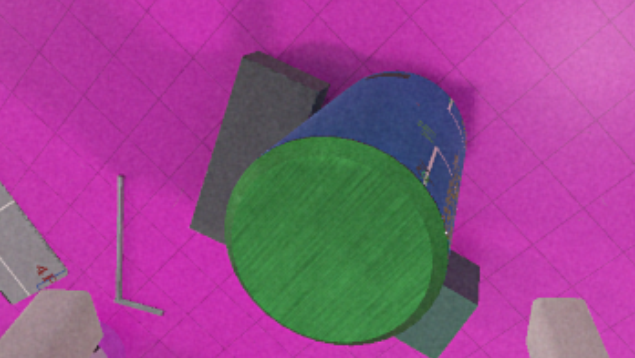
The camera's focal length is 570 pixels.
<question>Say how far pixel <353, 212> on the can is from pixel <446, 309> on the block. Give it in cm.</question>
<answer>12 centimeters</answer>
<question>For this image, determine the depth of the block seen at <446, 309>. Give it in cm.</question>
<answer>25 centimeters</answer>
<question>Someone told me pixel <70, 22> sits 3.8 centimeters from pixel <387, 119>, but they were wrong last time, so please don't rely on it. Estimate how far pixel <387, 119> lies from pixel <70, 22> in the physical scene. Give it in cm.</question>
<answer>19.7 centimeters</answer>
